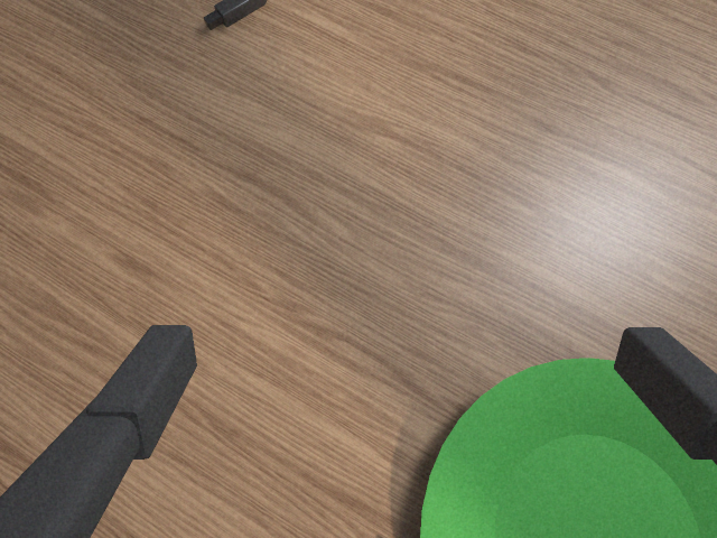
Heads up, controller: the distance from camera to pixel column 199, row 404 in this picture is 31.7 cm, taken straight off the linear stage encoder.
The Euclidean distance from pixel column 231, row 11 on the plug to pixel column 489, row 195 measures 26.4 cm.
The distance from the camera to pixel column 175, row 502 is 30 cm.
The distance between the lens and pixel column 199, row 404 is 31.7 cm.
